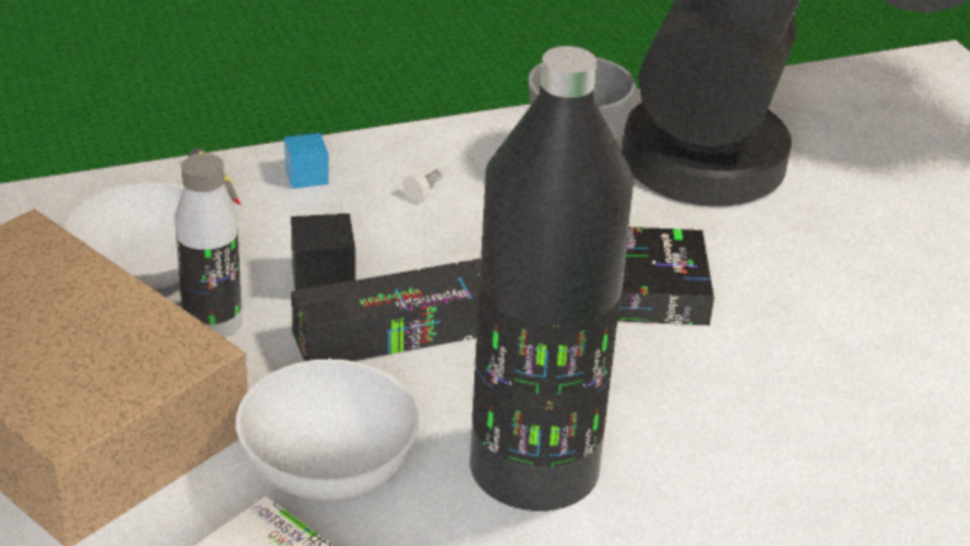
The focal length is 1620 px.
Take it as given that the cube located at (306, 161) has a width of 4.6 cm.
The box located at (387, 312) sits 147 cm from the camera.
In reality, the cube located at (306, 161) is 4.6 cm wide.
